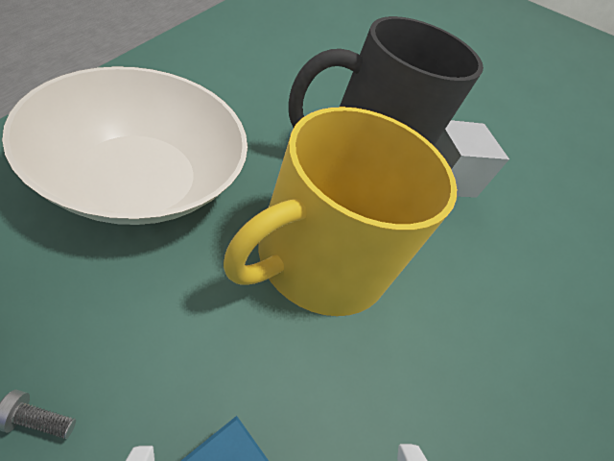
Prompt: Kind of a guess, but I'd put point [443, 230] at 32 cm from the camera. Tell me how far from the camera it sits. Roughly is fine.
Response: about 31 cm

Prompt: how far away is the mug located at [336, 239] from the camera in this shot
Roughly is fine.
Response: about 19 cm

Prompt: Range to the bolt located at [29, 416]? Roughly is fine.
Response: about 16 cm

